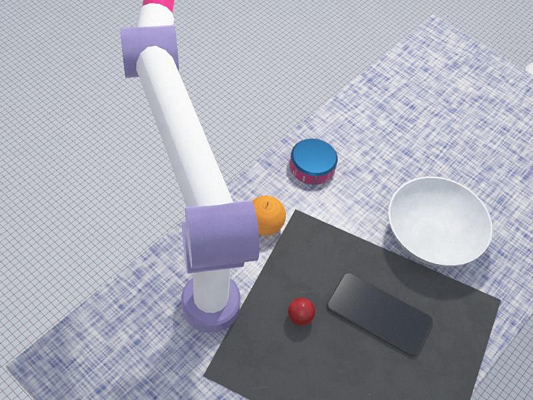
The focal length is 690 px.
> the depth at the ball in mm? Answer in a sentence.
I'd say 1056 mm.
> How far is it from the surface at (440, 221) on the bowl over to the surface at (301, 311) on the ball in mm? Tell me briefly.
Close to 327 mm.
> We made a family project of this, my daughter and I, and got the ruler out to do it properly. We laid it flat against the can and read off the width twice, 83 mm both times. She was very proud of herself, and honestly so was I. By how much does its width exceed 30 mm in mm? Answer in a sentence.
It works out to 53 mm.
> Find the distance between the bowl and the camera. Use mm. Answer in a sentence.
It's 1217 mm away.
